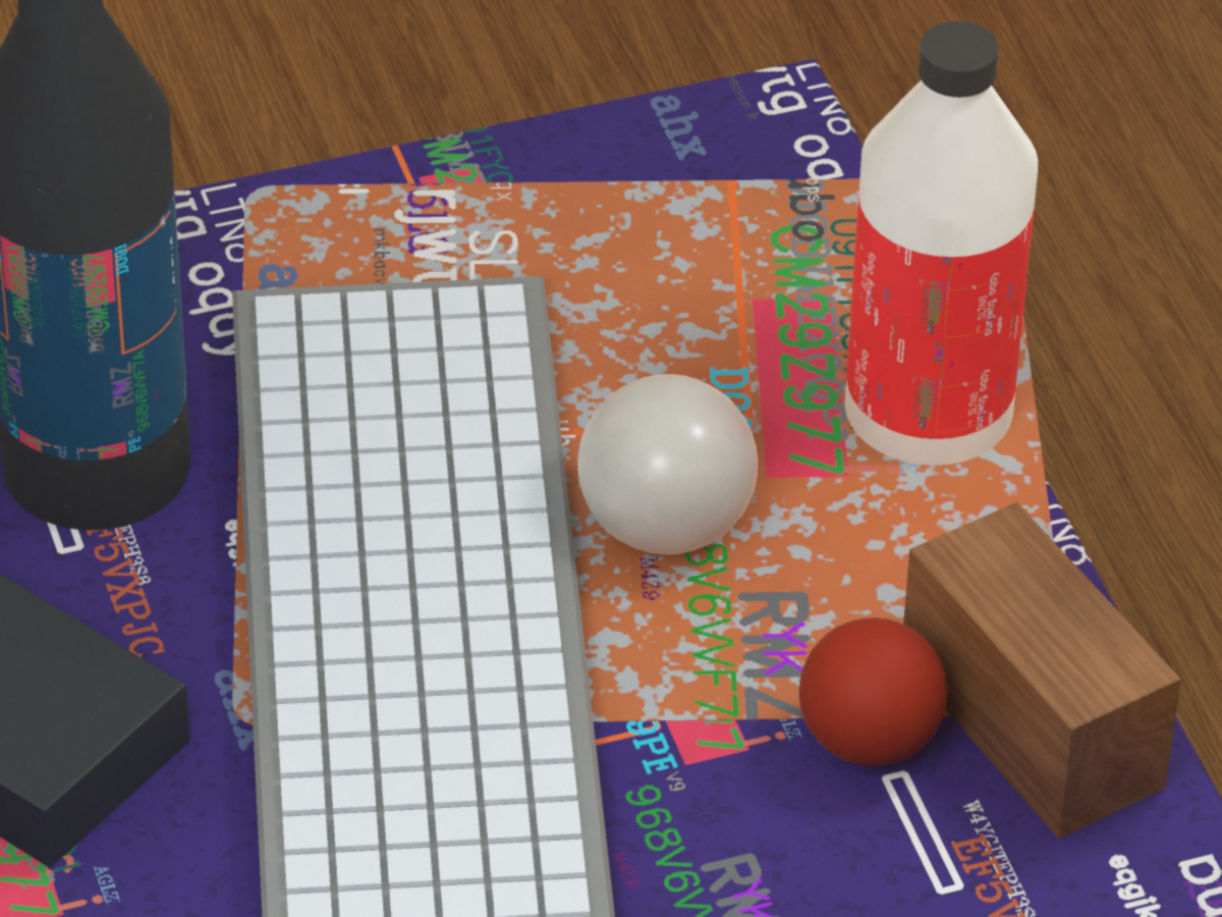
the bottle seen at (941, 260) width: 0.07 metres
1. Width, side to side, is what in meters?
I'll go with the given 0.07 metres.
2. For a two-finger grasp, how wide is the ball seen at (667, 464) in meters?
0.07 metres wide.
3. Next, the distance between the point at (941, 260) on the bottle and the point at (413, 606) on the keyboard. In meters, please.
Straight line: 0.25 metres.
